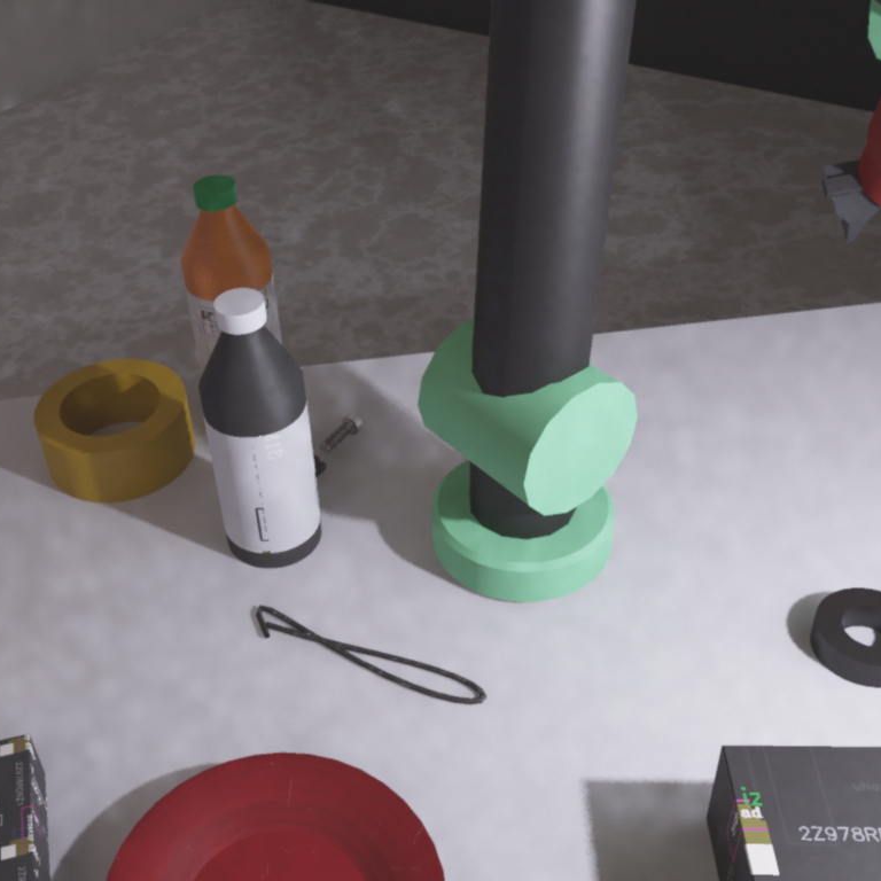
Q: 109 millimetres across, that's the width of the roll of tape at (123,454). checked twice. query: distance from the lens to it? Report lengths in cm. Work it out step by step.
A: Actual size = 10.9 cm (given)
Edge pixels: (41, 445), (189, 416)
Apparent size = sqrt((189 - 41)^2 + (445 - 416)^2) = 151 px
Focal length ≈ 1180 px
Distance from the camera = focal length * actual size / apparent size = 1180 * 10.9 / 151 = 85.2 cm
